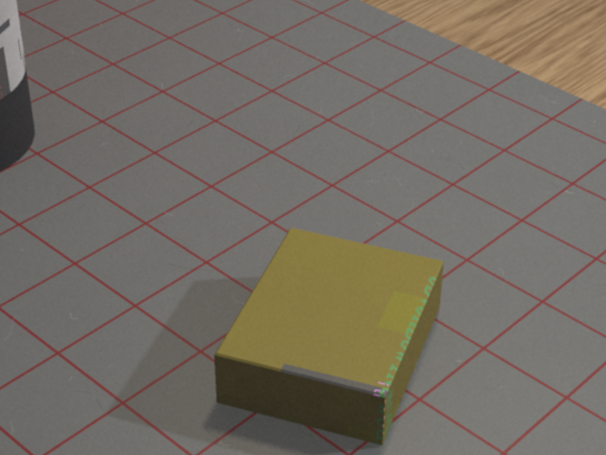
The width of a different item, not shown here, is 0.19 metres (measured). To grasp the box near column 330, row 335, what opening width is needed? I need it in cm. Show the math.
Distance ≈ 54.5 cm
Edge pixels: (242, 309), (420, 355)
Span in pixels = √((420 - 242)² + (355 - 309)²) = 184 px
Focal length ≈ 1300 px
Real span = distance × span in pixels / focal length = 54.5 × 184 / 1300 = 7.7 cm
